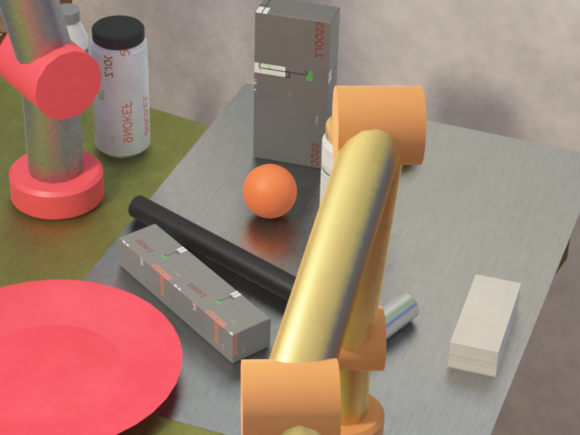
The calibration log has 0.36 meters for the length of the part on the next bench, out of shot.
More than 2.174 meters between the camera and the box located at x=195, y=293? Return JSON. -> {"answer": false}
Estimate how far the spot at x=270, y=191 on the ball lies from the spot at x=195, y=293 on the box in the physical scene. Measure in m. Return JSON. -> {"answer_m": 0.178}
